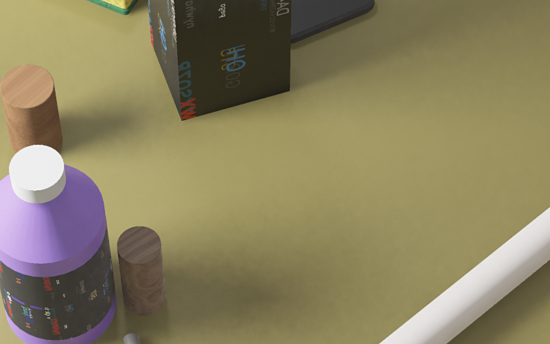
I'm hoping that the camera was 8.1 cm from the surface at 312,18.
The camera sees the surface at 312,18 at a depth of 128.5 cm.
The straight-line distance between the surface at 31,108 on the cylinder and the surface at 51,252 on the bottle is 14.6 cm.
